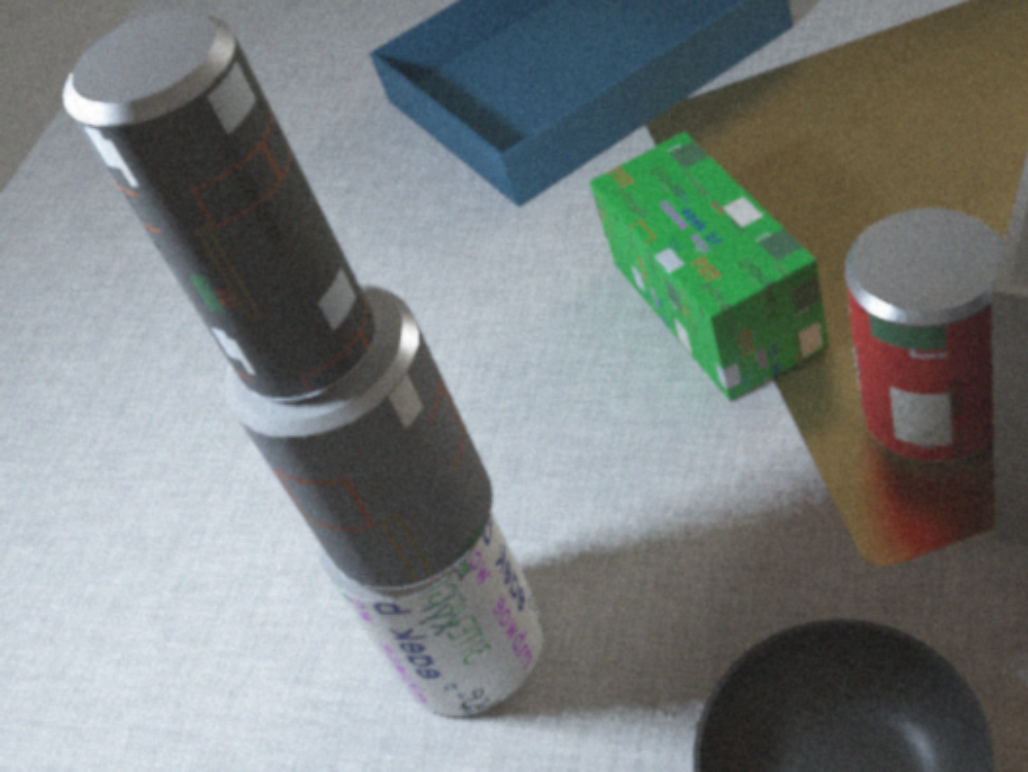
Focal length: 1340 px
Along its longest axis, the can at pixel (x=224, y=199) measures 0.137 meters.
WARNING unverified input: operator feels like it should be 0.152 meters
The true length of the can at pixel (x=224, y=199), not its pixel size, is 0.137 meters.
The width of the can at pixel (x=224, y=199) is 0.05 meters.
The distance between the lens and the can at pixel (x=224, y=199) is 0.408 meters.
